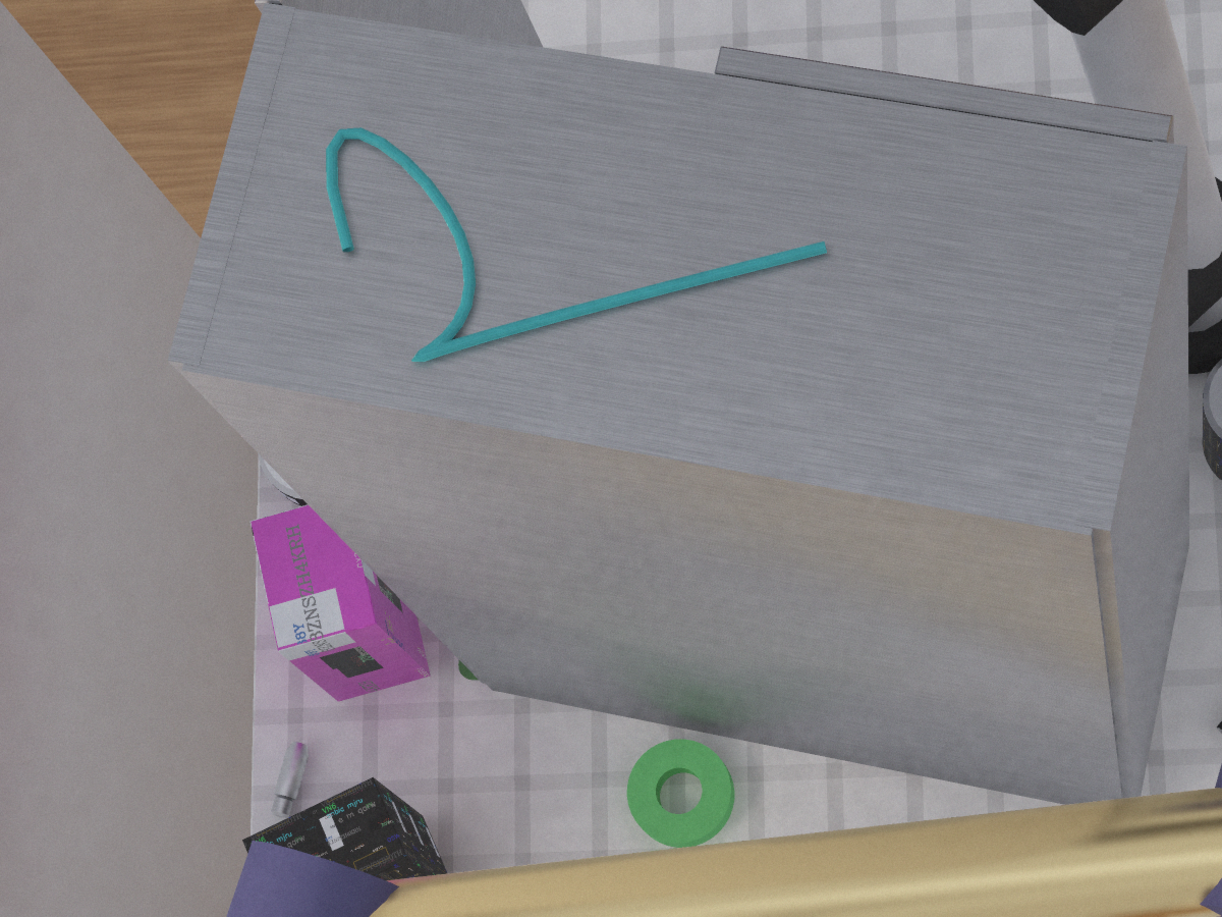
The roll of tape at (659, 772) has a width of 0.07m.
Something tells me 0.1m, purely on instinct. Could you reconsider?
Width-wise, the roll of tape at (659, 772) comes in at 0.07m.
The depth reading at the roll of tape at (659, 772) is 2.29m.
